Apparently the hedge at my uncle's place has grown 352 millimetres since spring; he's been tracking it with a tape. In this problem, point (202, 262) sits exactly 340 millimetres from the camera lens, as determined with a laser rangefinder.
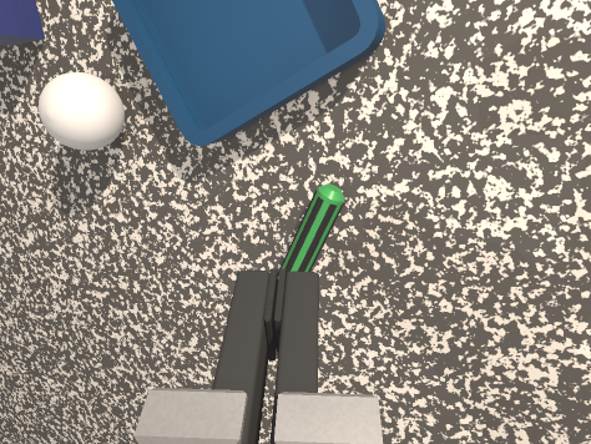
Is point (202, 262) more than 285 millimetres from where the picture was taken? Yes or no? yes
